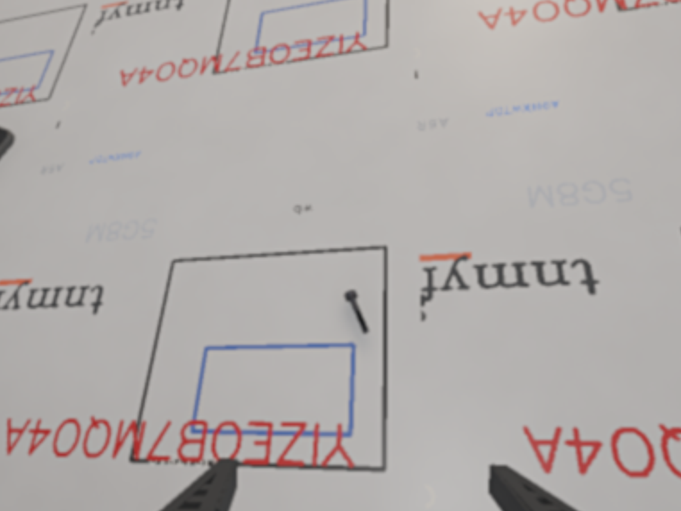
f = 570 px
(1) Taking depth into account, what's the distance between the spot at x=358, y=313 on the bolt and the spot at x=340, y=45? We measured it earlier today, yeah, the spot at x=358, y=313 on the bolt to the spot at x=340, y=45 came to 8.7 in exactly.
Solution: Straight line: 8.7 in.
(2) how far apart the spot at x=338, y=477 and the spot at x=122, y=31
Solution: It comes to 16.7 in.
